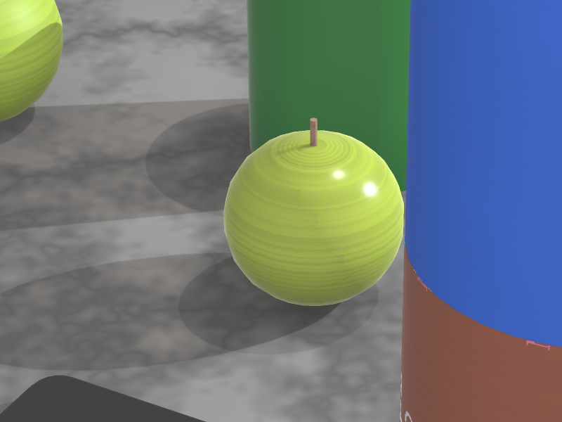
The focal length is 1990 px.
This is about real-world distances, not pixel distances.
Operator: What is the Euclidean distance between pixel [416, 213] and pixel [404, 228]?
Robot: ~319 millimeters
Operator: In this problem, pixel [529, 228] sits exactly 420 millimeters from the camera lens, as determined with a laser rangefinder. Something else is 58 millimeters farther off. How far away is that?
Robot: 478 millimeters
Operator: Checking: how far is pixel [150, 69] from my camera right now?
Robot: ~890 millimeters
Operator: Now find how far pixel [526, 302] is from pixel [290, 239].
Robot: ~268 millimeters
